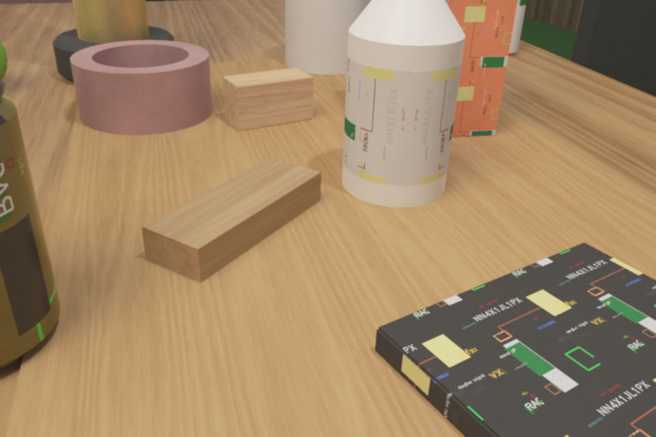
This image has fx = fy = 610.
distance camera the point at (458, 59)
0.352 m
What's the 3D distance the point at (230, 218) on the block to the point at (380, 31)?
0.132 m
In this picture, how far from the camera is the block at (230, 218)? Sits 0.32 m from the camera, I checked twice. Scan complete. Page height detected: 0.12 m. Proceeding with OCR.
0.32 m
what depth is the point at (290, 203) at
0.354 m
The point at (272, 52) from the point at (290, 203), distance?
0.413 m
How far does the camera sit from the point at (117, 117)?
0.465 m
